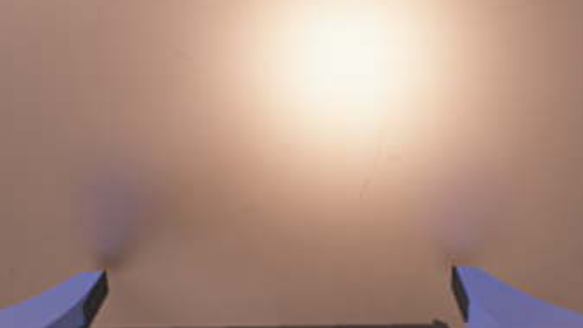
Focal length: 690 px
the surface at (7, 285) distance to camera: 190 millimetres.
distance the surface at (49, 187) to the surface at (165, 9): 56 millimetres.
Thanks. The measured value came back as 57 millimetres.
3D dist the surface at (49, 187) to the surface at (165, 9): 57 millimetres.
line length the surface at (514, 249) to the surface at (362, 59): 66 millimetres.
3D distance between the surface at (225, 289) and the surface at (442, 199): 64 millimetres.
